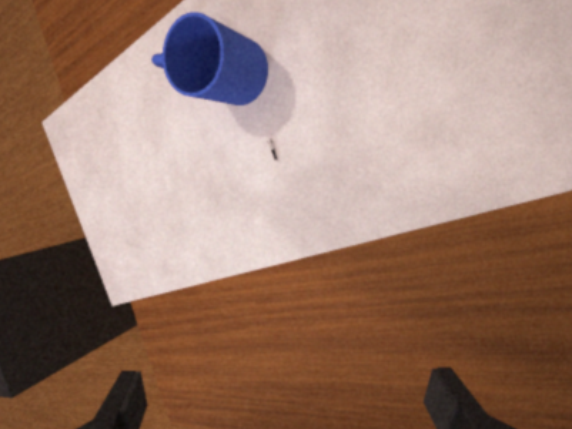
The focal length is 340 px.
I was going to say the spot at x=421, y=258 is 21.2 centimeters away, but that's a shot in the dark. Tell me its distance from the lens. 32.1 centimeters
